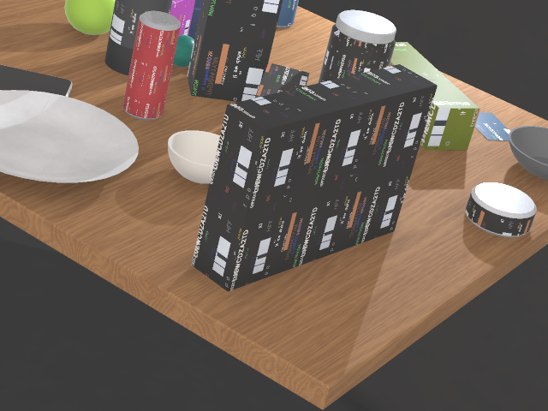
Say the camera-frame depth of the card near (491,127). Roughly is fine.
2.1 m
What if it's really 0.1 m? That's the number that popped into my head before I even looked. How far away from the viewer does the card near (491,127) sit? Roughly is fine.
2.1 m
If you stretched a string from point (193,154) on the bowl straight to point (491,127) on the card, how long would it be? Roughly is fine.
0.5 m
